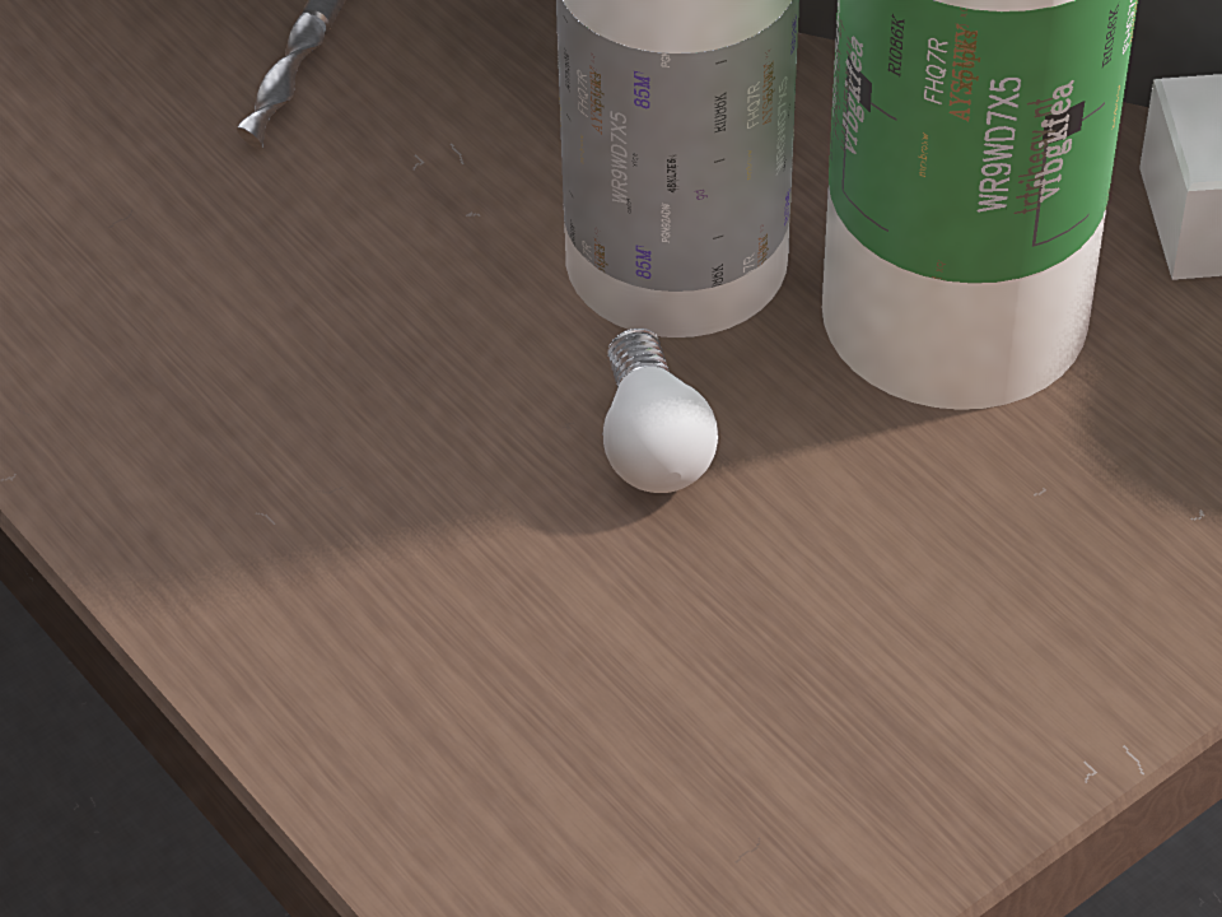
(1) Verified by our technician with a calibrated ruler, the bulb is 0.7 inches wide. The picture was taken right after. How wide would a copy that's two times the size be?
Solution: That would be 1.4 inches.
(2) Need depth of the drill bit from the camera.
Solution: Depth: 24.5 inches.
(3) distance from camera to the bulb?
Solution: Depth: 21.4 inches.
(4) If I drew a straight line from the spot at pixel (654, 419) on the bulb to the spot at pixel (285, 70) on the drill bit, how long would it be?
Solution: Straight line: 5.1 inches.
